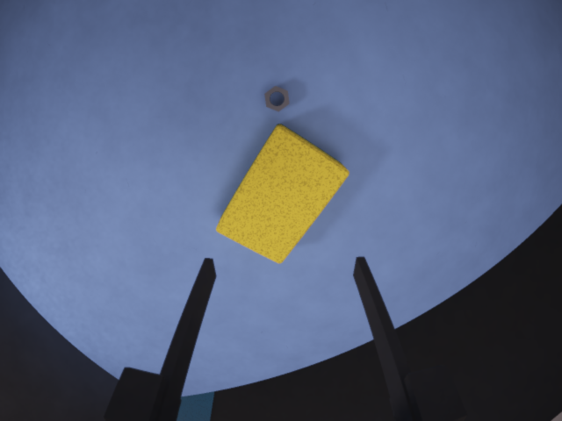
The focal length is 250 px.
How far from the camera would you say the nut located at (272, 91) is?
19.1cm
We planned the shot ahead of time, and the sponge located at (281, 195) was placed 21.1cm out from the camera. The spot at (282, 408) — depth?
52.7cm
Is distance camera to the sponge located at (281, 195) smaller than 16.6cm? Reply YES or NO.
NO
